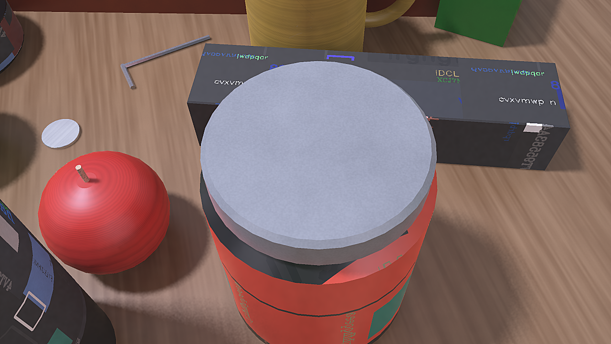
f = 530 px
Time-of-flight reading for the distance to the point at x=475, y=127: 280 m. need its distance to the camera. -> 280 m can't be right. It looks like about 281 mm.
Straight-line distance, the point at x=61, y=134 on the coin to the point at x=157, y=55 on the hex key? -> 84 mm
